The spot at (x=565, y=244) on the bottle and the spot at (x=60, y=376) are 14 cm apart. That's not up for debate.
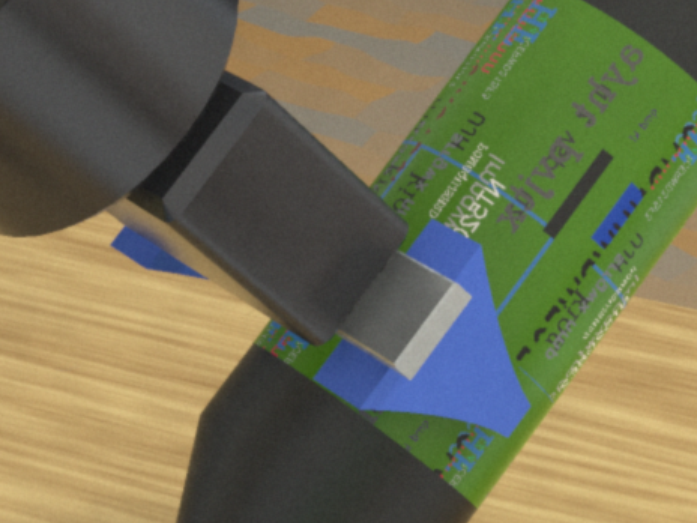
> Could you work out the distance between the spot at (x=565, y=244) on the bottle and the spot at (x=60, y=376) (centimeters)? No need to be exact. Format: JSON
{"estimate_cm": 14}
